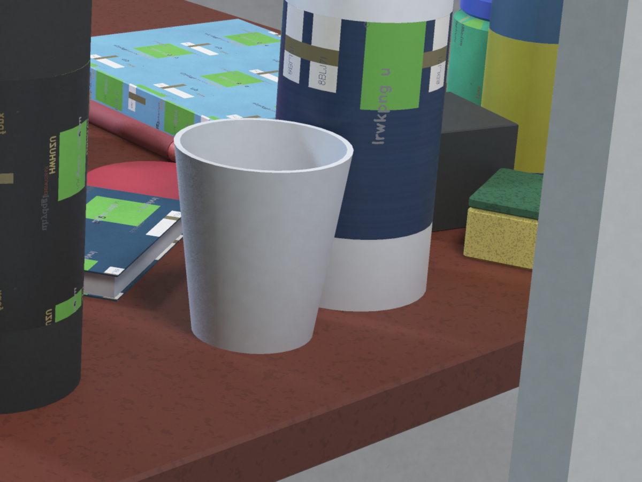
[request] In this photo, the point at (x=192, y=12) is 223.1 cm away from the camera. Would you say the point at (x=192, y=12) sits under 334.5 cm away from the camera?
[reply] yes
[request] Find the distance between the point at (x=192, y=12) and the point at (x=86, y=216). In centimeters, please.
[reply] 77.8
